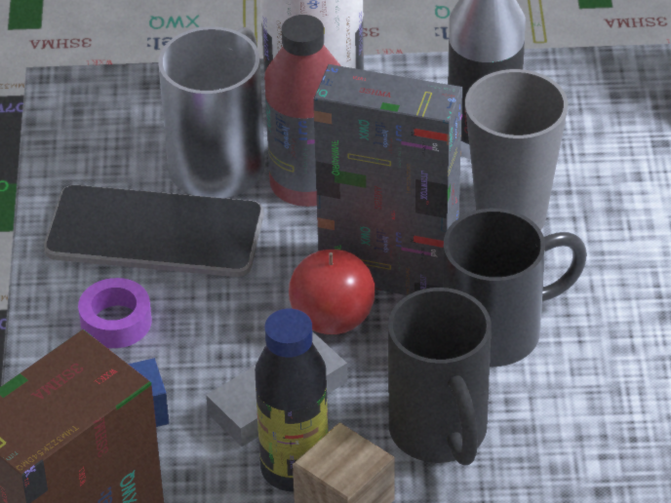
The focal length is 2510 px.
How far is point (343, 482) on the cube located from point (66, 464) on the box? It's about 0.7 ft.
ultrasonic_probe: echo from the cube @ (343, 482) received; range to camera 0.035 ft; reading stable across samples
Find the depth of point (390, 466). 5.3 ft from the camera.
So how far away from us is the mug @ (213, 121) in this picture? About 5.9 ft from the camera.
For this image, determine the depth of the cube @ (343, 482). I think there's been a mix-up: it looks like 5.3 ft, not 0.035 ft.
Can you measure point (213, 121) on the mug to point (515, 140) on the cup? approx 0.7 ft
